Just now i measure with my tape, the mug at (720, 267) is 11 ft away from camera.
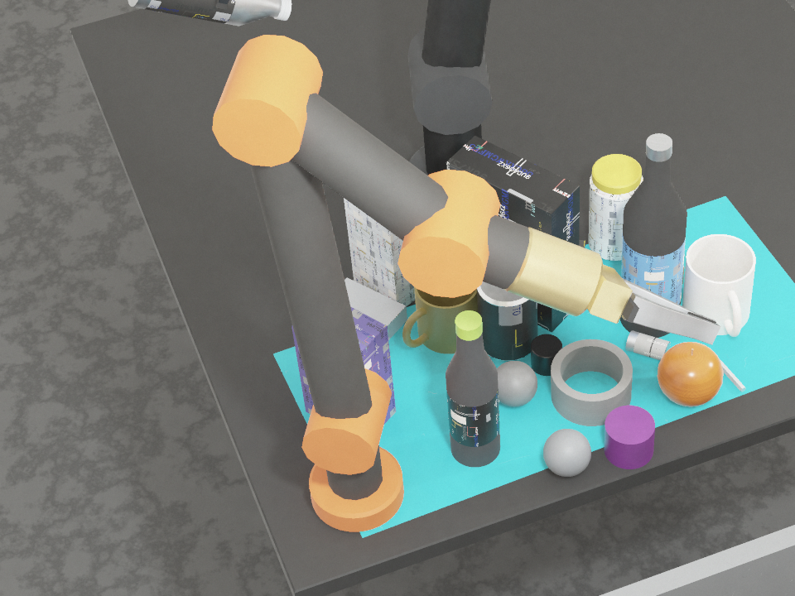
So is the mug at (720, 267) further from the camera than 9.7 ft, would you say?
Yes.
